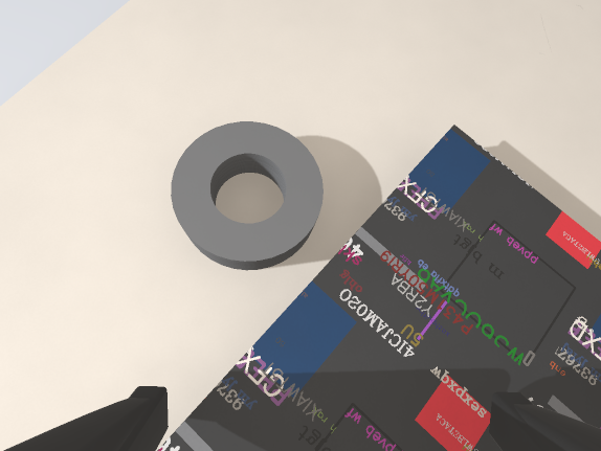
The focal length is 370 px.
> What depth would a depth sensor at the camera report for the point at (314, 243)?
about 17 centimetres
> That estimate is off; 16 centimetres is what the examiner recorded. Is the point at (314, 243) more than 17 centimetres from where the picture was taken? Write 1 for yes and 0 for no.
0
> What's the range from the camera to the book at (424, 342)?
about 13 centimetres
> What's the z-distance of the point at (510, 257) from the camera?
about 14 centimetres
